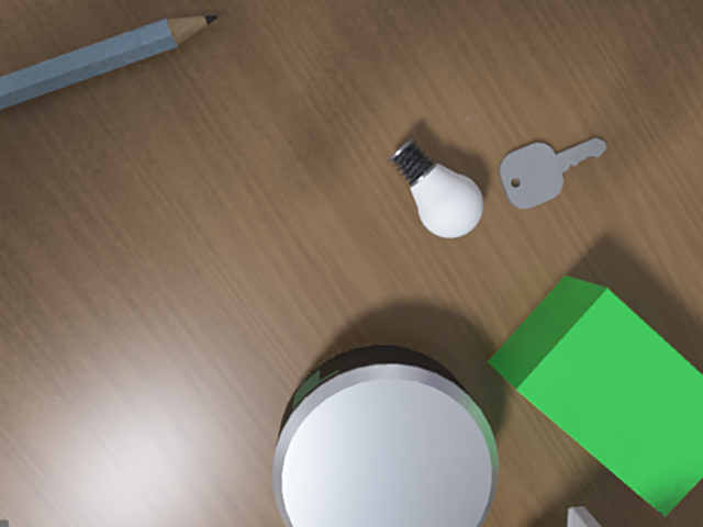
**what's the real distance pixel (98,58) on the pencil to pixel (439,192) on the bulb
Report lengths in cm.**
around 13.5 cm

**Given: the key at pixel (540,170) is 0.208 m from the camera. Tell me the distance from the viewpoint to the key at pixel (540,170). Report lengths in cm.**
20.8 cm

